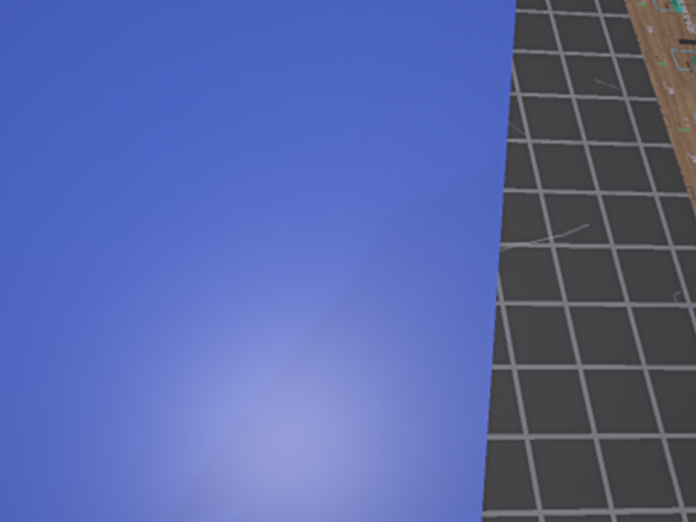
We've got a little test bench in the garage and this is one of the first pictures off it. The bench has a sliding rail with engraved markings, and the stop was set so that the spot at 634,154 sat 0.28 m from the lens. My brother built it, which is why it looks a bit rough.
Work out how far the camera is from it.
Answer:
The camera sees the spot at 634,154 at a depth of 0.28 m.
